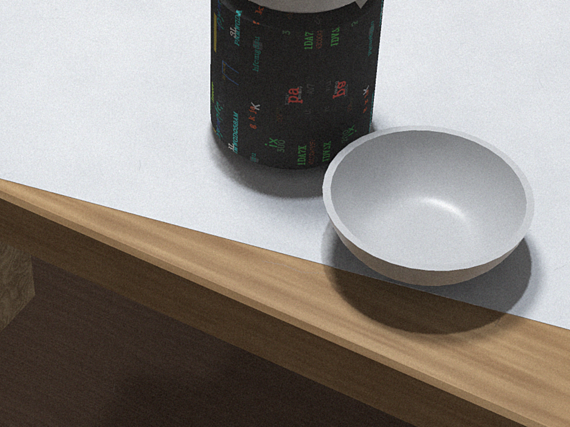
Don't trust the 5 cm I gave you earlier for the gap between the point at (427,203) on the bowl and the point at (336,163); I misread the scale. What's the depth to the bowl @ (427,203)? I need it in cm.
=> Approximately 59.7 cm
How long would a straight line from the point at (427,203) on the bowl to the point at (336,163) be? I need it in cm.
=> Approximately 4.4 cm
